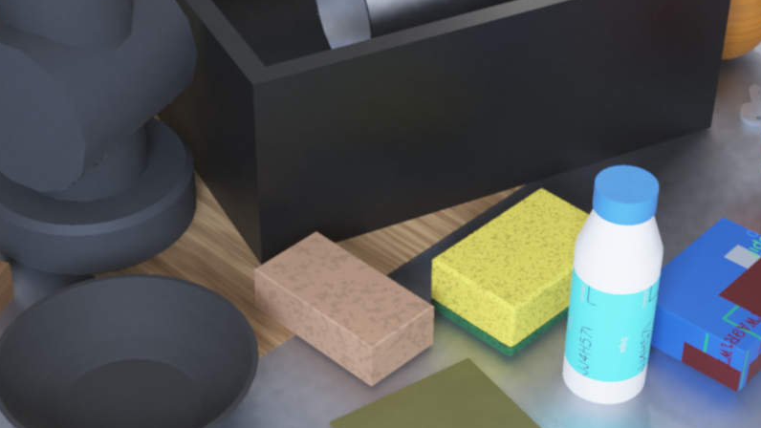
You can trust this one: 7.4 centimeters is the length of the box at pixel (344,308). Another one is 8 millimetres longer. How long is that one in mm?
82 millimetres

